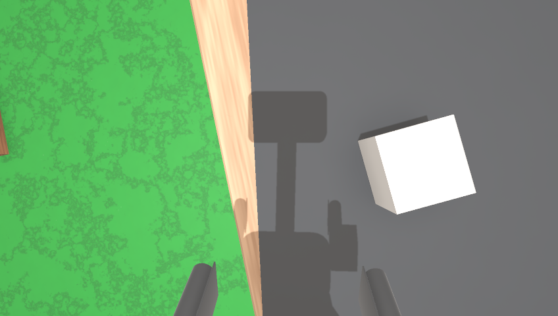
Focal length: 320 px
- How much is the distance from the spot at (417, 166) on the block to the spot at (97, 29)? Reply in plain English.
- 55.2 inches
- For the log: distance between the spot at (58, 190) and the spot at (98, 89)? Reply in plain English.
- I'd say 16.8 inches.
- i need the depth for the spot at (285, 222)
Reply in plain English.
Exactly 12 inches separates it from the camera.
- Depth: 12 inches.
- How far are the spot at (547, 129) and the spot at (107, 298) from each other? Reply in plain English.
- 56.6 inches
